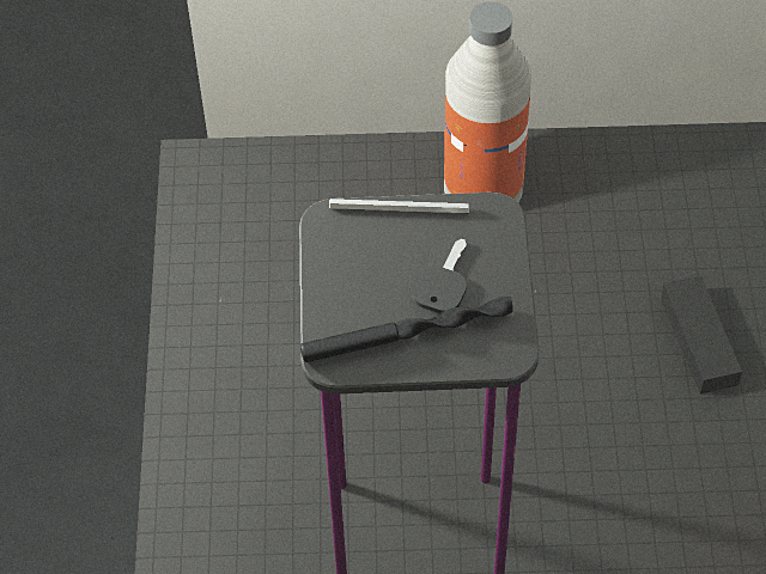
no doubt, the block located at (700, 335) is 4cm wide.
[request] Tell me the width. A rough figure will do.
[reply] 4cm.
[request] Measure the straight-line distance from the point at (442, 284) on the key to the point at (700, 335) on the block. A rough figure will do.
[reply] 47cm.
